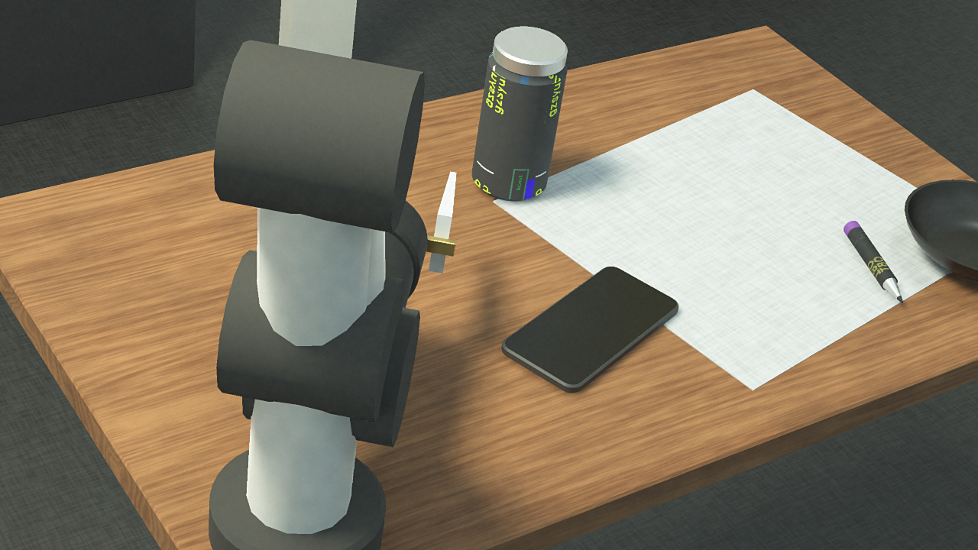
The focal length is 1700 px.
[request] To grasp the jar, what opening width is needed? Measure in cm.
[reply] 7 cm
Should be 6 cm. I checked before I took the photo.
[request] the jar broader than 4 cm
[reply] yes
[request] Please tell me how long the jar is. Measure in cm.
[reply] 14 cm
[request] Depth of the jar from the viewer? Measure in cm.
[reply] 131 cm
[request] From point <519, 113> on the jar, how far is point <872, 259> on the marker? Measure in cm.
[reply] 30 cm
